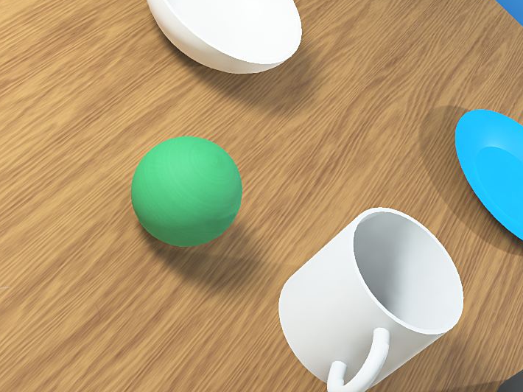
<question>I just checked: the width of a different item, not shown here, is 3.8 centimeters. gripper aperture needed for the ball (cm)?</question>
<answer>6.5 centimeters</answer>
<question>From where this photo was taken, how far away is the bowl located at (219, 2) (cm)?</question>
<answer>83.7 centimeters</answer>
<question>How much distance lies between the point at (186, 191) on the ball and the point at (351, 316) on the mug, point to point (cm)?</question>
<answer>12.3 centimeters</answer>
